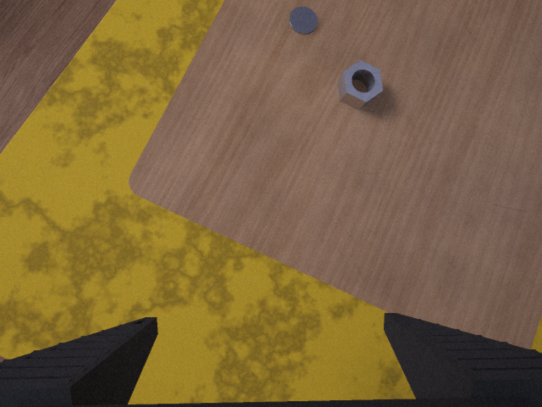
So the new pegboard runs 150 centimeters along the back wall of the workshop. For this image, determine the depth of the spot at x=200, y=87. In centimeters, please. About 25.3 centimeters
